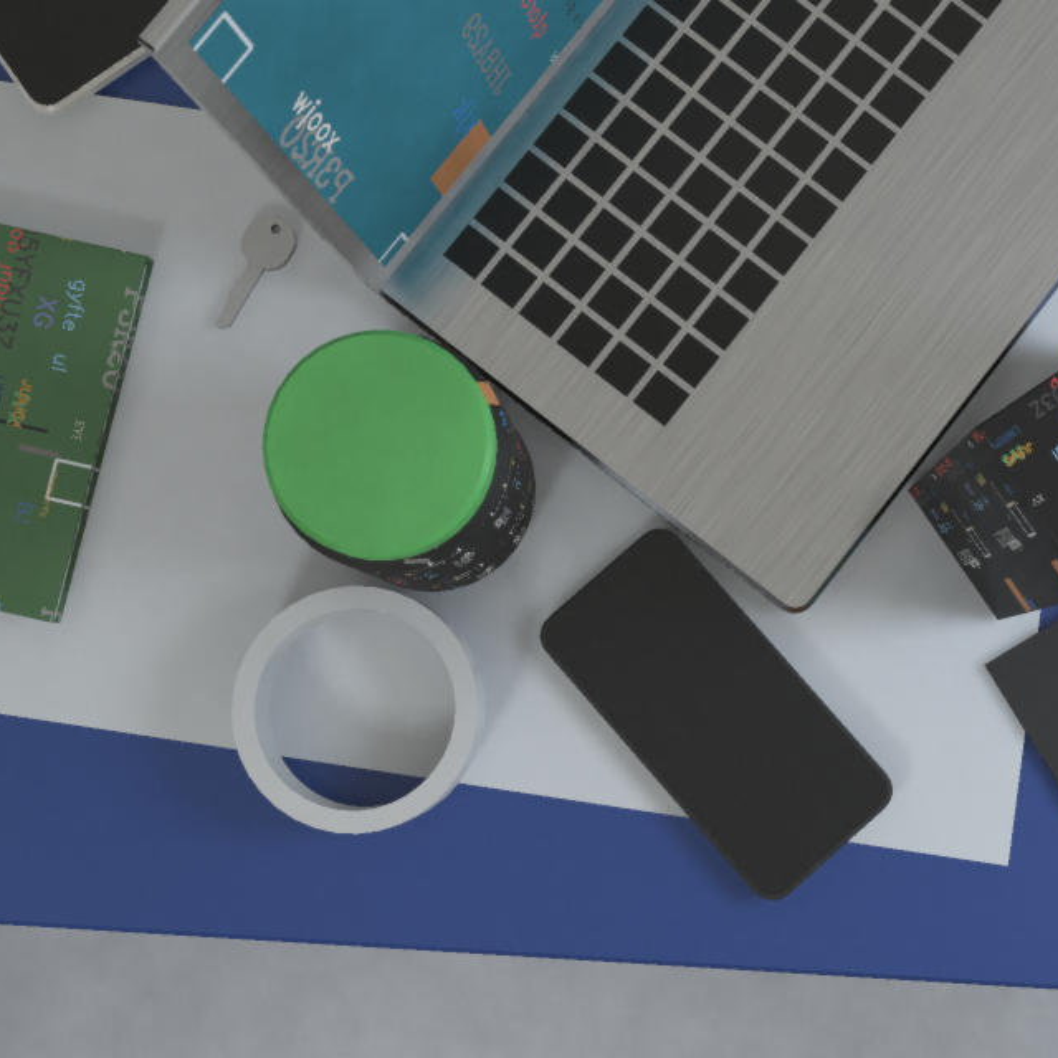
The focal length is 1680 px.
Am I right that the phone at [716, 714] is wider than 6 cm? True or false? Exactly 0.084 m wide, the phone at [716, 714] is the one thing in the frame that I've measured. True
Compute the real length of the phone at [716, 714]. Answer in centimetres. 17.6
